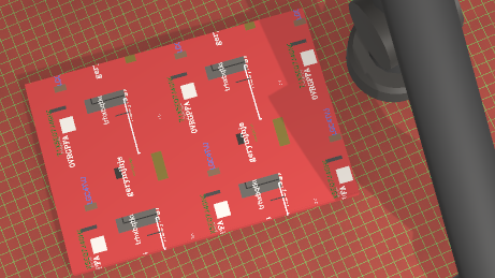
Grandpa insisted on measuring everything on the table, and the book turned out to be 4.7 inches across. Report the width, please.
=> 4.7 inches
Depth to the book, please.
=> 28.5 inches
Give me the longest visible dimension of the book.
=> 6.8 inches
